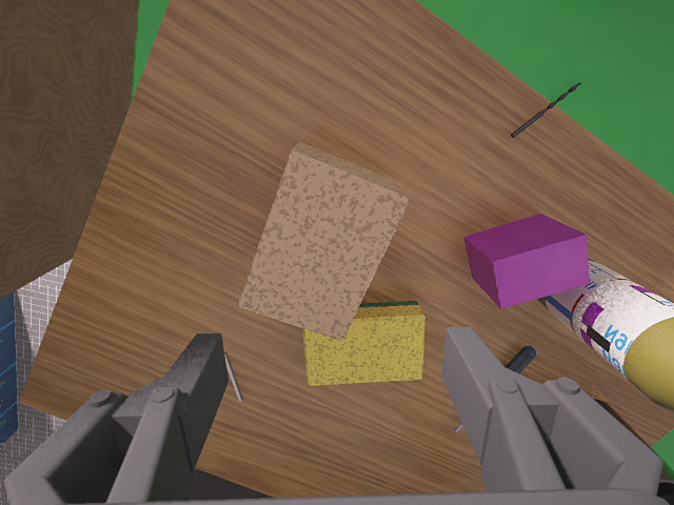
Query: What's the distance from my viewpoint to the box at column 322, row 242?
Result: Maybe 0.209 m.
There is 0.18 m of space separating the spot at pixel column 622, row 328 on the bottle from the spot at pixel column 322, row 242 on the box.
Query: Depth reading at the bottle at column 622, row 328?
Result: Depth: 0.208 m.
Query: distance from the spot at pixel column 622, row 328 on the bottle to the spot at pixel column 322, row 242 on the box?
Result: 0.18 m
